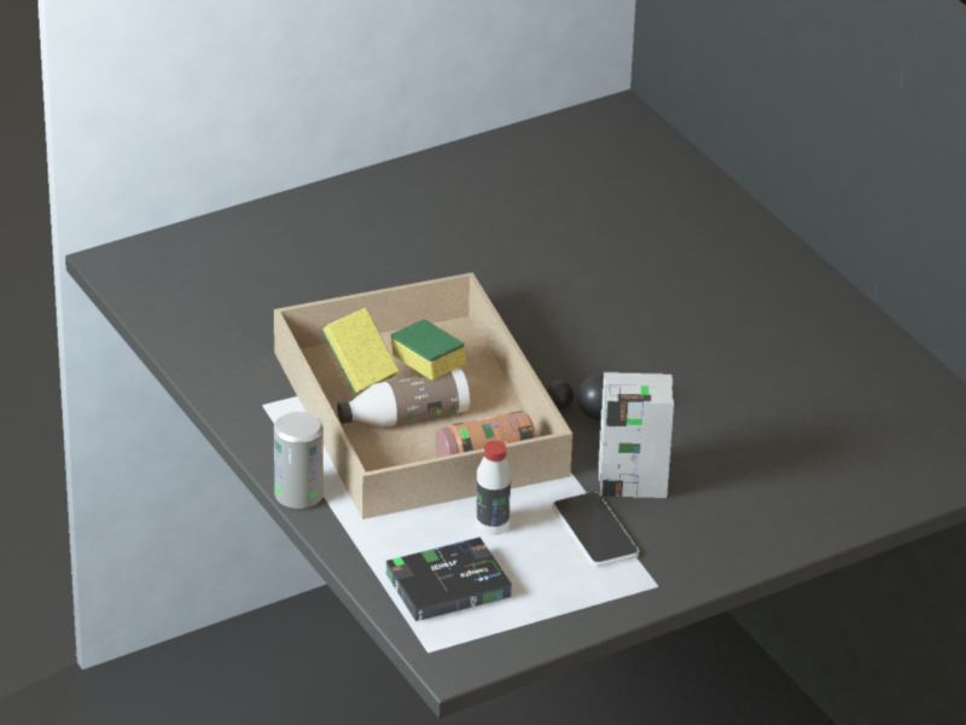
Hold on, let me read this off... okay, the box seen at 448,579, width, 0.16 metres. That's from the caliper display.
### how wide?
0.16 metres

